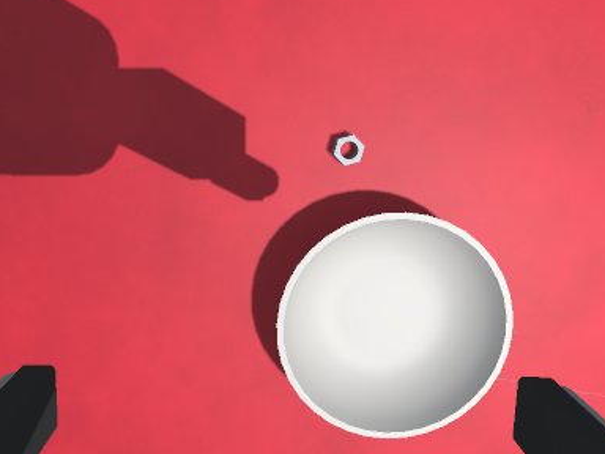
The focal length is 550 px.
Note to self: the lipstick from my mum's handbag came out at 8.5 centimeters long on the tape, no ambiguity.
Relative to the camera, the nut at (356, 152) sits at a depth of 26.3 centimeters.
